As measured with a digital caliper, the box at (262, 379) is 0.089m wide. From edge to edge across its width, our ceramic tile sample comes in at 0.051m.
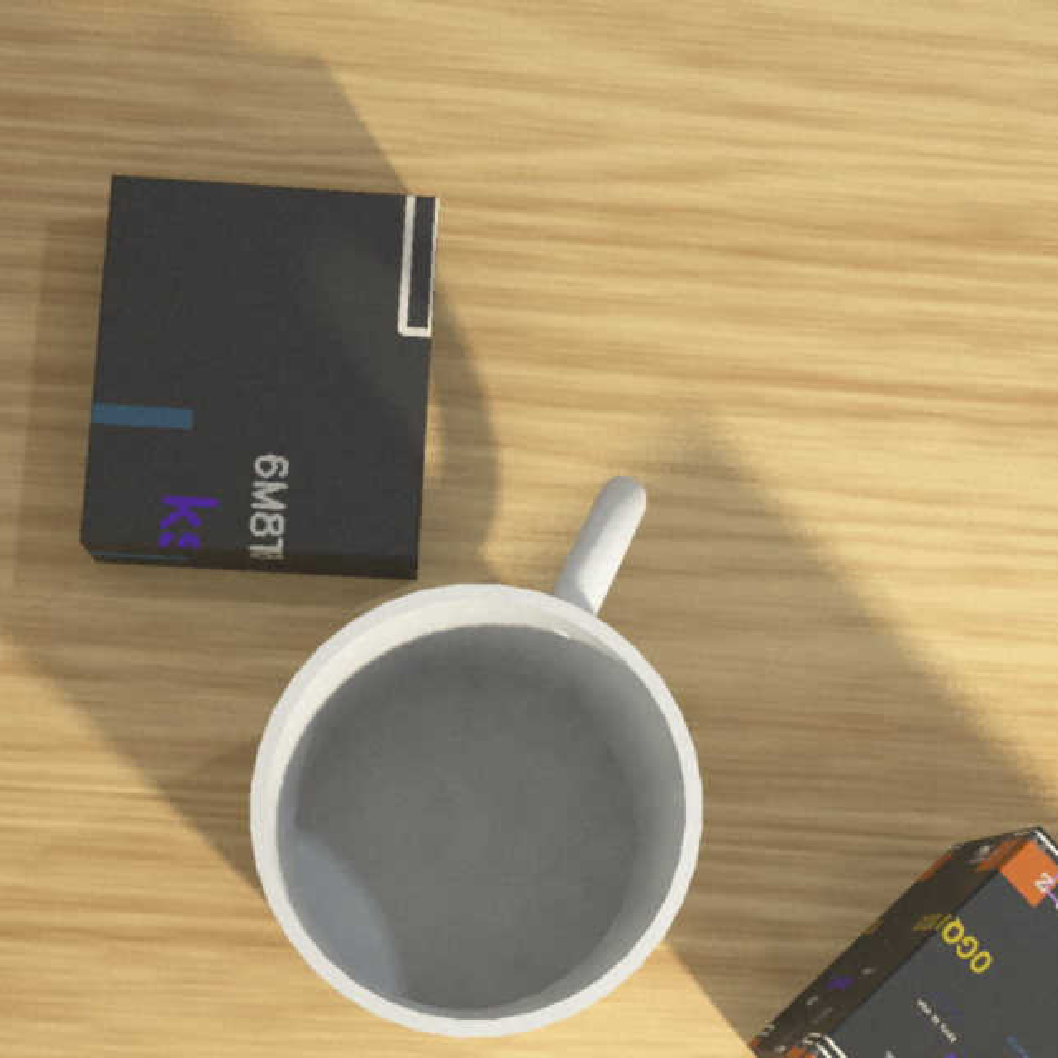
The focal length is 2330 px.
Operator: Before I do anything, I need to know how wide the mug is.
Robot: 0.101m
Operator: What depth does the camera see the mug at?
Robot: 0.645m
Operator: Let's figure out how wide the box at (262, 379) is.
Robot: 0.089m
